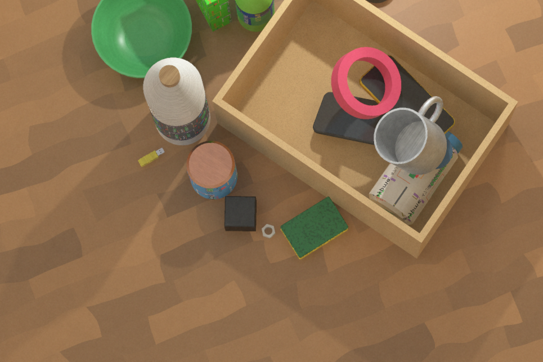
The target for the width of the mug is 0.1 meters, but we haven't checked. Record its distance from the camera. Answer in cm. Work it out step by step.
Physical span ≈ 10.5 cm
Opposite edges: (374, 140), (444, 134)
Span in the image = sqrt((444 - 374)^2 + (140 - 134)^2) = 70 px
Focal length ≈ 2230 px
Depth = focal length * physical span / span in the image = 2230 * 10.5 / 70 = 334.5 cm
